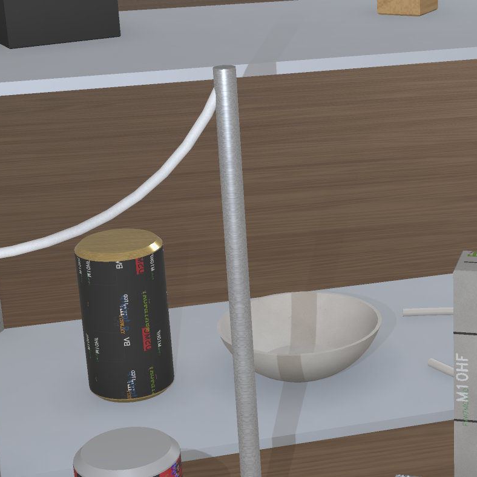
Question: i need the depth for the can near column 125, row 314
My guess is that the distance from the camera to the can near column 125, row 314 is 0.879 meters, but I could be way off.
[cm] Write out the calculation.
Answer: Real size ~ 13.3 cm
Opposite edges: (116, 229), (135, 401)
Size in pixels = sqrt((135 - 116)**2 + (401 - 229)**2) = 173 px
Focal length ~ 1230 px
Depth = focal length * real size / size in pixels = 1230 * 13.3 / 173 = 94.6 cm
